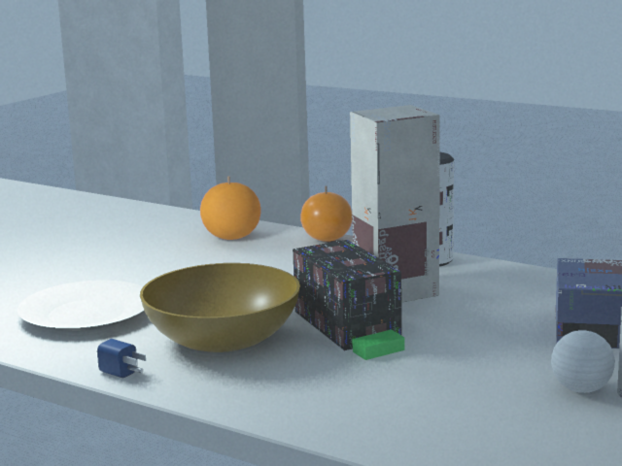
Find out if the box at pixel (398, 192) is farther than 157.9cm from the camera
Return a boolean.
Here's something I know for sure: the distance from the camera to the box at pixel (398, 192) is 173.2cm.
True.
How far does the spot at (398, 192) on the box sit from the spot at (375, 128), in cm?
10.9cm.
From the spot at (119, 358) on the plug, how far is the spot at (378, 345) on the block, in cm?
35.4cm.
